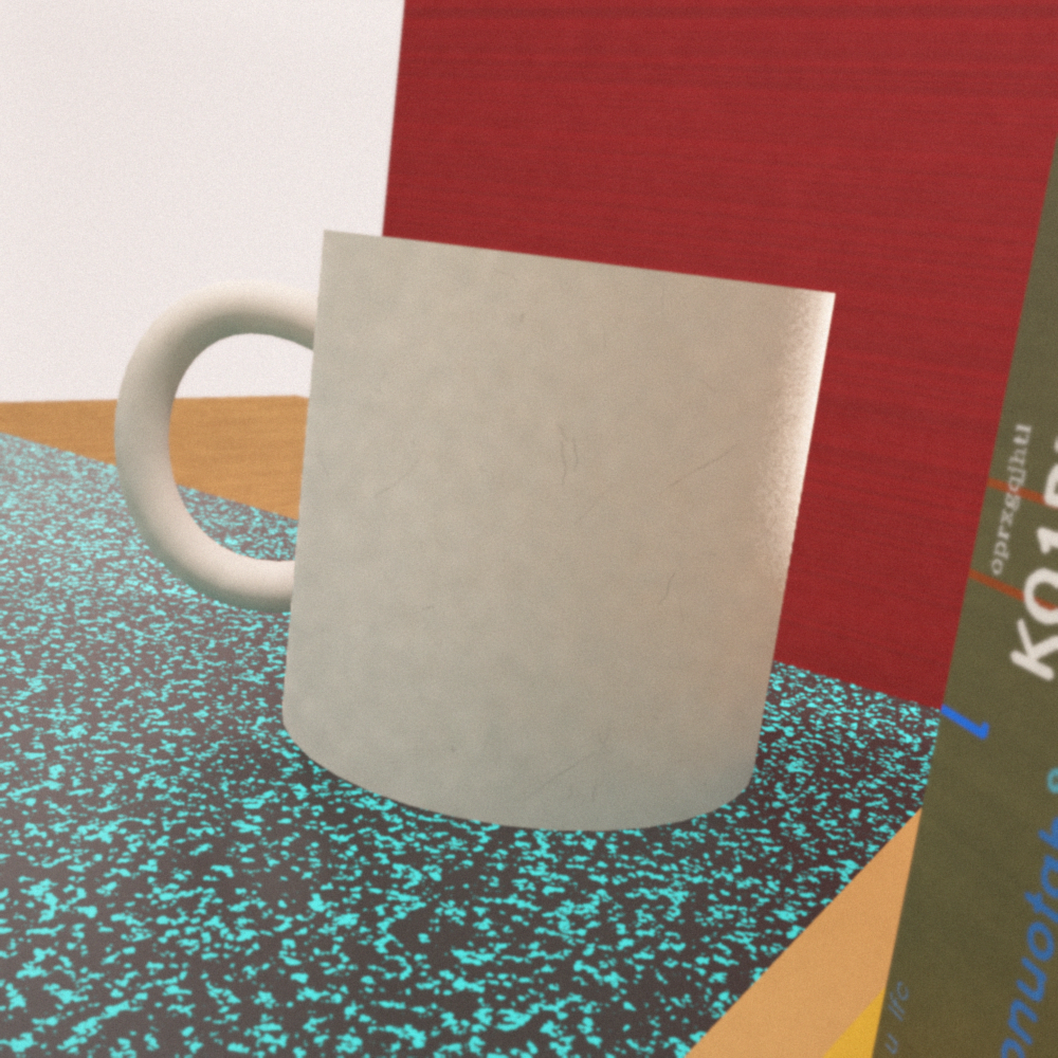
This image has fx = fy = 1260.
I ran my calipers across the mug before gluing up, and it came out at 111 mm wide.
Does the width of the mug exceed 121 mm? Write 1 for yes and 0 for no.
0
